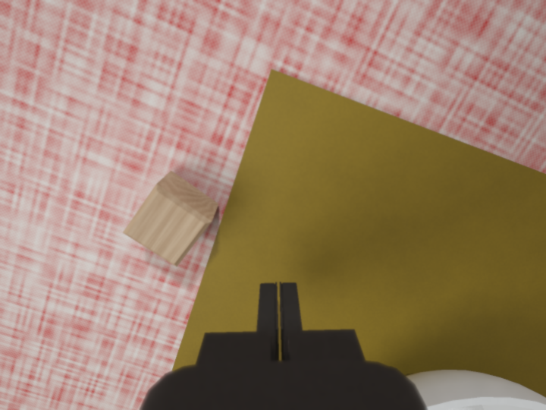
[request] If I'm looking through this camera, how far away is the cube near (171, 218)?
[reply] 10.1 cm.
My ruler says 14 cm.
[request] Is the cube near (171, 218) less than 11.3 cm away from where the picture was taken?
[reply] No.
